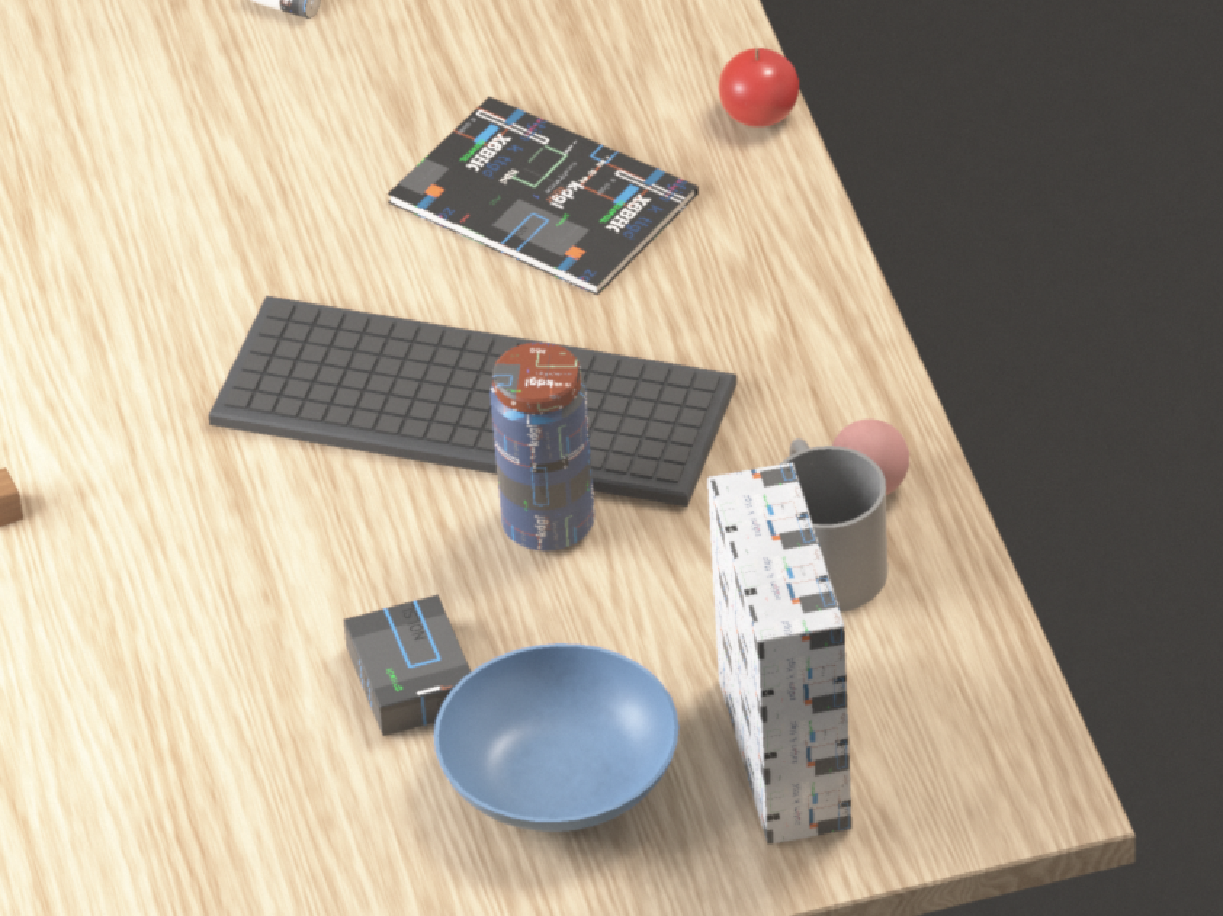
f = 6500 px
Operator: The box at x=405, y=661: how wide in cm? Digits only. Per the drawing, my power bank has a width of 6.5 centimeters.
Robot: 7
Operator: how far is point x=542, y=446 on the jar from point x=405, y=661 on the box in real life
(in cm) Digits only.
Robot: 18
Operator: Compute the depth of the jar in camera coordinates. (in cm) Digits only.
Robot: 450
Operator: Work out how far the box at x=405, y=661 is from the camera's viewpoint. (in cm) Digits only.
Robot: 447
